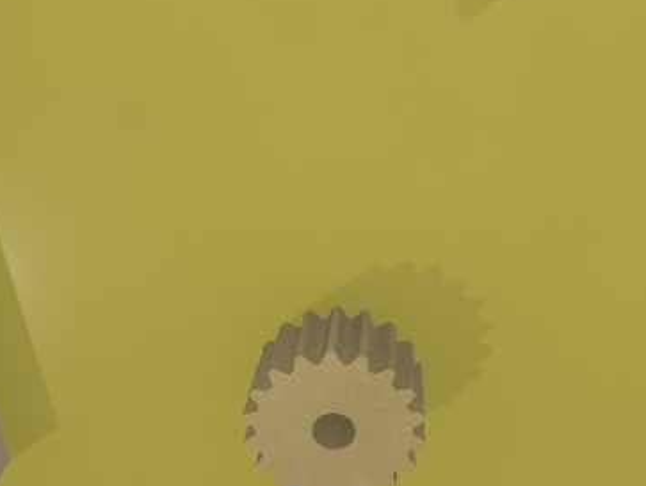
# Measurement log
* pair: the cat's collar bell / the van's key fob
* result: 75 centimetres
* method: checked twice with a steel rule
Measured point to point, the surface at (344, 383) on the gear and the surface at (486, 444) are 5.2 centimetres apart.
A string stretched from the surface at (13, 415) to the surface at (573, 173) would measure 15.5 centimetres.
